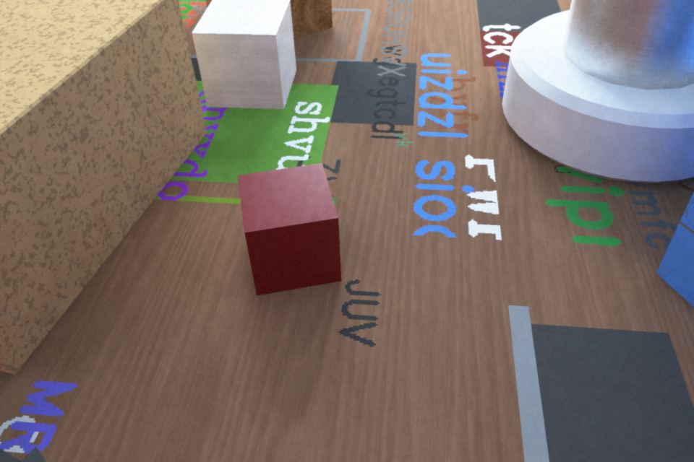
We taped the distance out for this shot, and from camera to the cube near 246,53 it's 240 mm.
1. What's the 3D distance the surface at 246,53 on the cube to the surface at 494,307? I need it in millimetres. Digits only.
137
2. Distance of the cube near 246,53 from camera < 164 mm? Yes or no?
No
